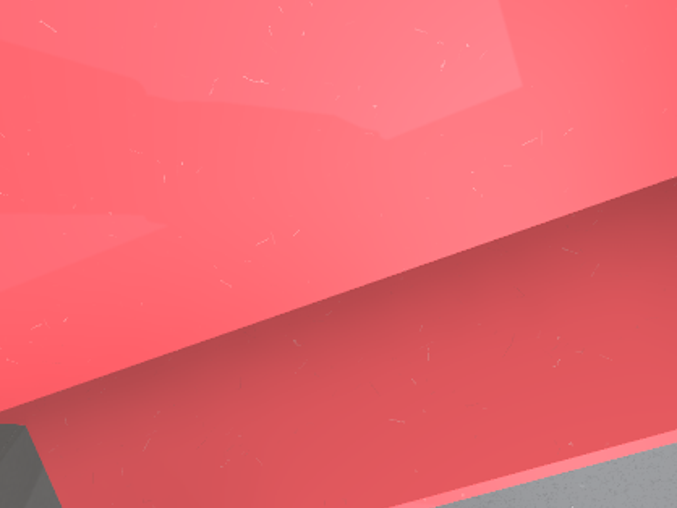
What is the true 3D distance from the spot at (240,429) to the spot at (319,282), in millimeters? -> Measured point to point, the spot at (240,429) and the spot at (319,282) are 42 mm apart.
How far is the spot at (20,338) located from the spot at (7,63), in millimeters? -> Measured in 3D, the distance from the spot at (20,338) to the spot at (7,63) is 78 mm.
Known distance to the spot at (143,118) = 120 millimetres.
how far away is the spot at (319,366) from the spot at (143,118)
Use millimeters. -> In the real scene, the spot at (143,118) and the spot at (319,366) are separated by 64 mm, point to point.
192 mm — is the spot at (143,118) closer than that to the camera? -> Yes.
